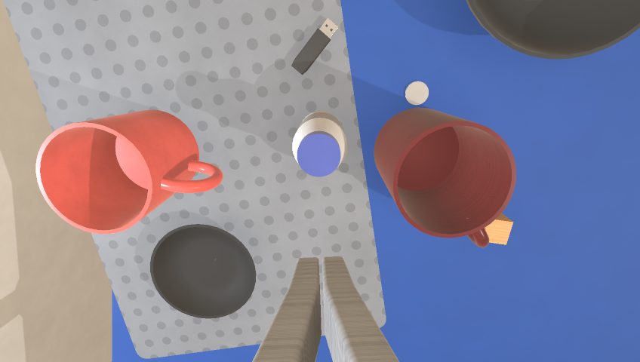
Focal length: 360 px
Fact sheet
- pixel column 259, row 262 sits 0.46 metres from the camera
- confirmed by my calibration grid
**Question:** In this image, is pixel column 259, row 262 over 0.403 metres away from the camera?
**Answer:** Yes.

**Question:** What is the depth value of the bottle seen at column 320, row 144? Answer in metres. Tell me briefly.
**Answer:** Depth: 0.292 metres.

